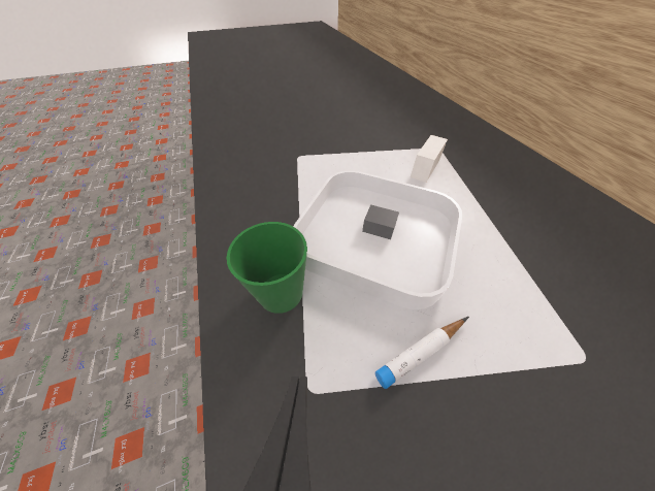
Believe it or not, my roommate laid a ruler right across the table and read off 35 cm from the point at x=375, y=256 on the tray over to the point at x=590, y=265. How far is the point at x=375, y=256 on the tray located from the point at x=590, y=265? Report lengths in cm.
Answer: 35 cm
